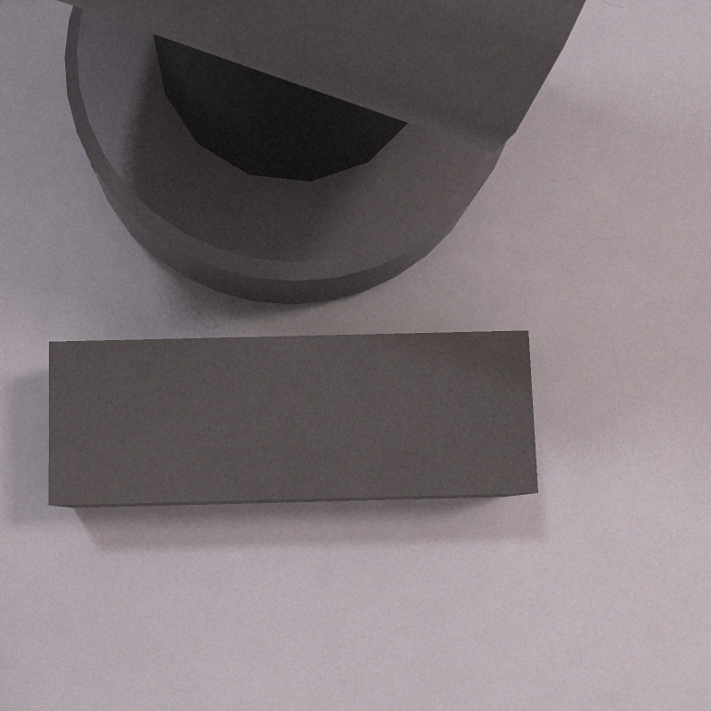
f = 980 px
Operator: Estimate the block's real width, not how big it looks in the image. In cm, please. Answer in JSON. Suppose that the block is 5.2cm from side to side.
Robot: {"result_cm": 5.2}
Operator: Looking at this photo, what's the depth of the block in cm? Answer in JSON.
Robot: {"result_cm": 30.6}
